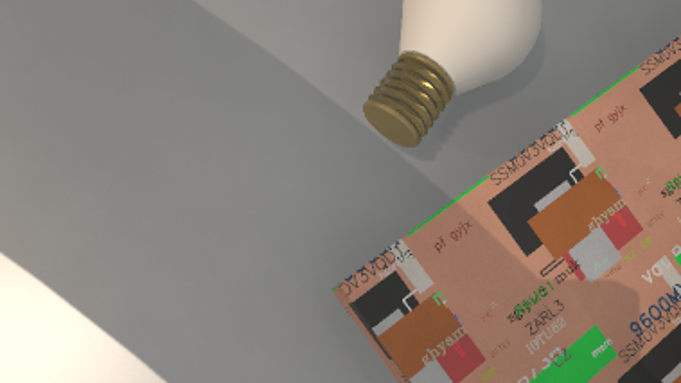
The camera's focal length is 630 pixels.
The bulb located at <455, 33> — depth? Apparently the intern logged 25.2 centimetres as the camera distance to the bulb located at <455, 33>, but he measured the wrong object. 22.6 centimetres
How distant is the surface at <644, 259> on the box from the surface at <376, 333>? 10.8 centimetres
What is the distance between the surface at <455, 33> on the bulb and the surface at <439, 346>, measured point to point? 11.1 centimetres
